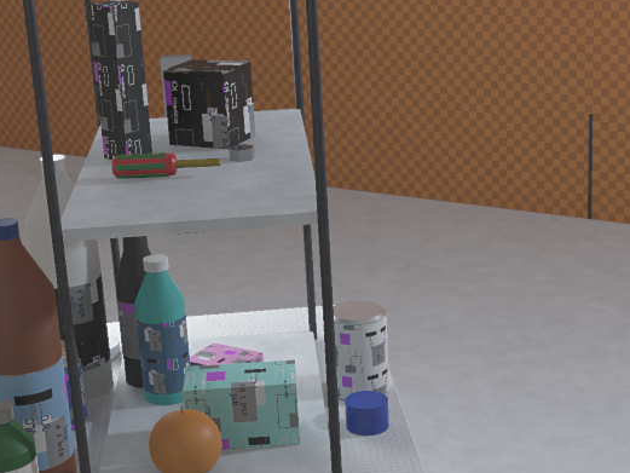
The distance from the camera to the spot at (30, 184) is 5.27 metres.
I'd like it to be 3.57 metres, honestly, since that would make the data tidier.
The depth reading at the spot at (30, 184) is 5.27 metres.
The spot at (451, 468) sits 2.86 metres from the camera.
